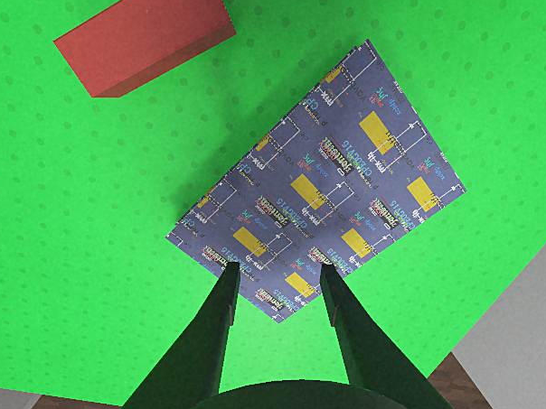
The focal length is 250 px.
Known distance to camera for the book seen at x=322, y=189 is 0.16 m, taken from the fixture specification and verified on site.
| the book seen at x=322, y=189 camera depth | 0.16 m |
